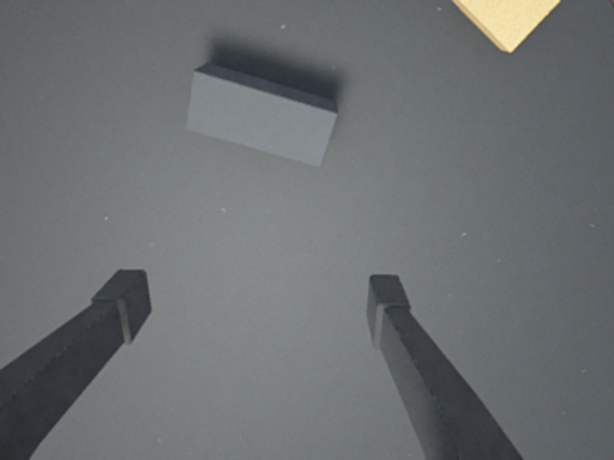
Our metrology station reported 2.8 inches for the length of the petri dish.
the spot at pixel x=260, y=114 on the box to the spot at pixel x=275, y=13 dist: 3.1 inches
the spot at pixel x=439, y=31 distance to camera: 12.5 inches
